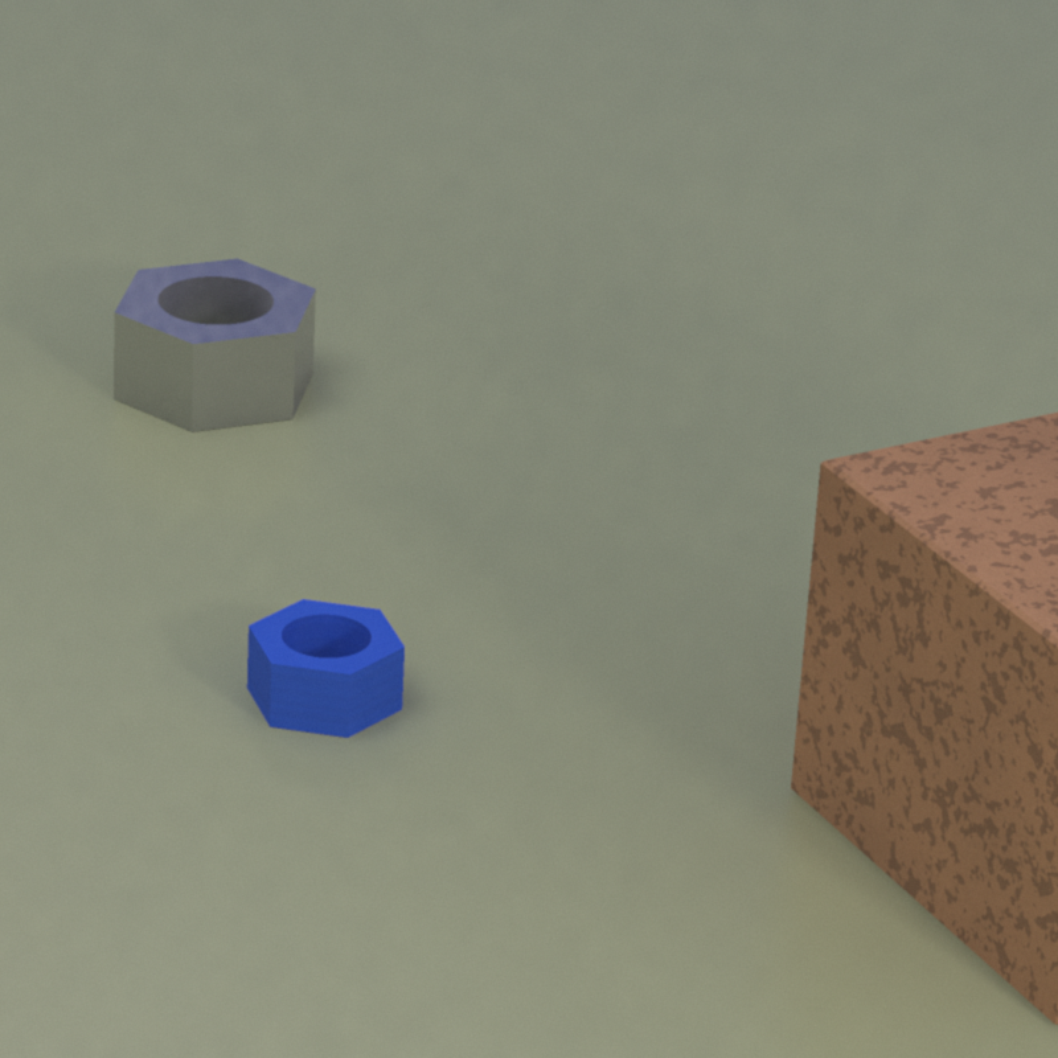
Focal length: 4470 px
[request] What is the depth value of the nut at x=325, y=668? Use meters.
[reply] 0.813 m
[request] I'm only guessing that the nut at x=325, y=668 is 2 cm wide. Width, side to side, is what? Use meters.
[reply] 0.029 m
